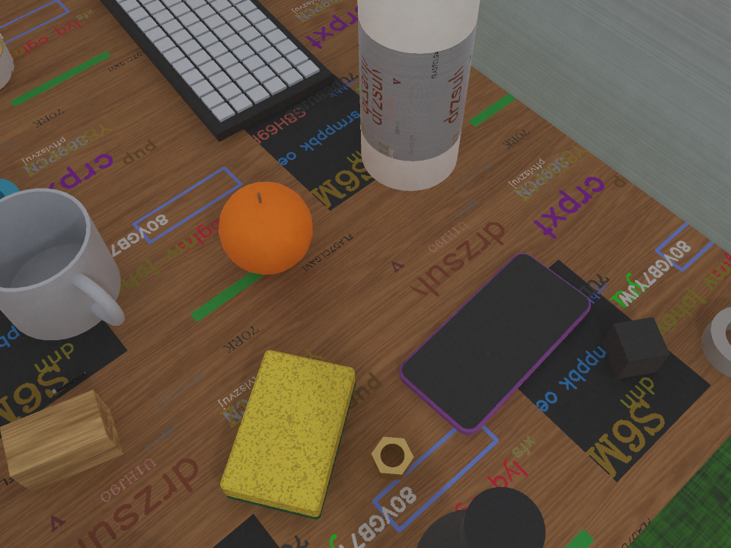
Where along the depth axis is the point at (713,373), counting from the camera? 55 centimeters.
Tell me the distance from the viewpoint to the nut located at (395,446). 51 centimeters.
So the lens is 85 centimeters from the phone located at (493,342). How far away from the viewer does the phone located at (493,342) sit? 85 centimeters.
